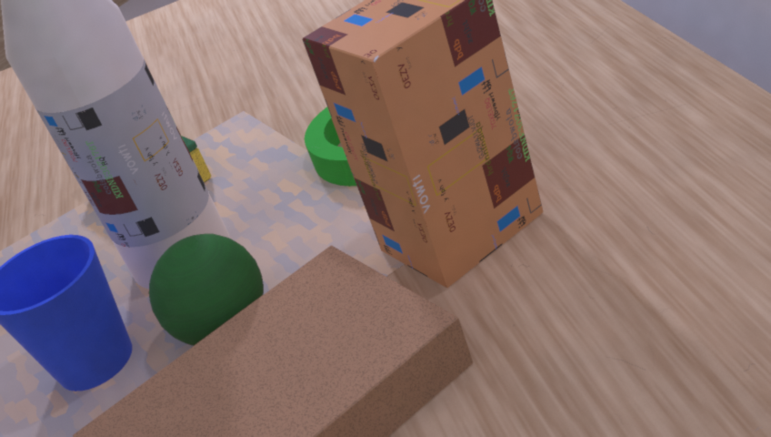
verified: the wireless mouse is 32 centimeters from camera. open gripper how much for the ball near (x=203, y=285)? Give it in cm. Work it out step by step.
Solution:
Distance from the camera ≈ 58.0 cm
Edges: (155, 315), (245, 249)
Size in the image = sqrt((245 - 155)^2 + (315 - 249)^2) = 112 px
Focal length ≈ 950 px
Real size = distance from the camera * size in the image / focal length = 58.0 * 112 / 950 = 6.8 cm
